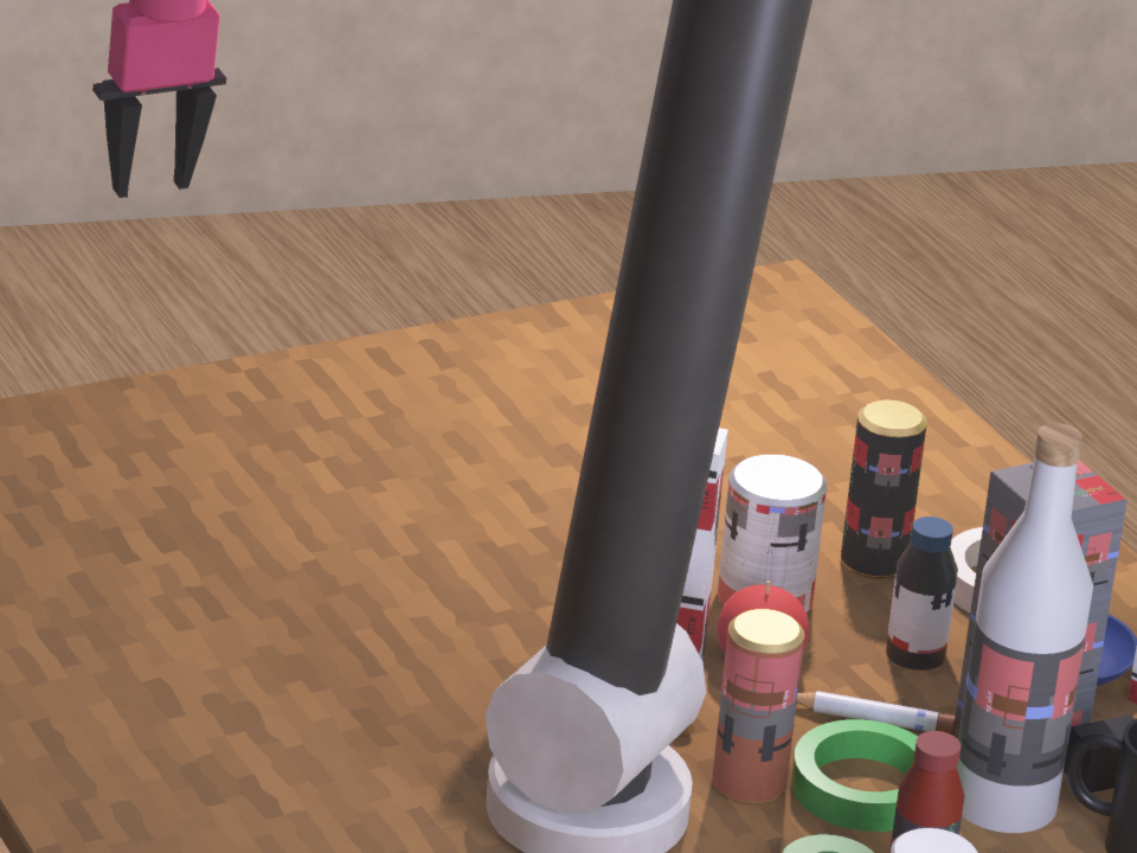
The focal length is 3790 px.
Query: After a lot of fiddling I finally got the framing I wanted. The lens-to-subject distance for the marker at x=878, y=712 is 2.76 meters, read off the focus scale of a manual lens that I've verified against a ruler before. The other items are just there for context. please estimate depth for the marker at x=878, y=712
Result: 2.76 meters.
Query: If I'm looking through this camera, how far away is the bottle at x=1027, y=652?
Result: The camera is 2.59 meters from the bottle at x=1027, y=652.
